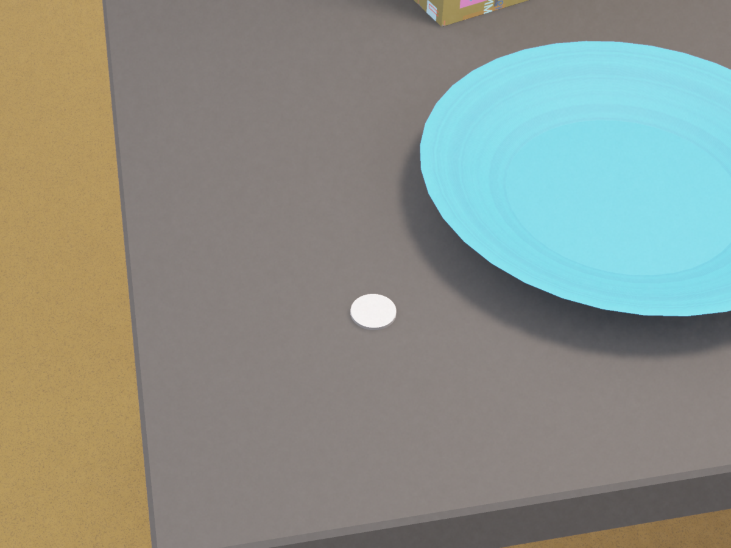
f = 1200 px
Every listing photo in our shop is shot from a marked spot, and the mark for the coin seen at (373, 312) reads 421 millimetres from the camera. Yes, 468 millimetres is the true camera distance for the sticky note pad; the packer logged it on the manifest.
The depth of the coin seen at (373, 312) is 421 millimetres.
